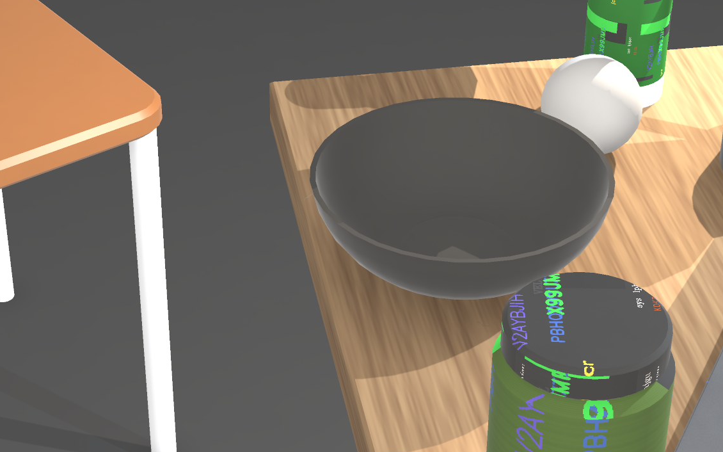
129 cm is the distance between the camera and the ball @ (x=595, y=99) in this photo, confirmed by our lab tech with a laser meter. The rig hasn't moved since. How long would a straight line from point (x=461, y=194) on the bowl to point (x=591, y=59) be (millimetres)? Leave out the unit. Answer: 136
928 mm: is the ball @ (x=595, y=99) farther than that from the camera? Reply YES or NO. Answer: YES
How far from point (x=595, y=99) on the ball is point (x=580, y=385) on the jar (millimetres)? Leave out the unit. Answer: 462
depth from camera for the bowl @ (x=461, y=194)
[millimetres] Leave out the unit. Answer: 1276
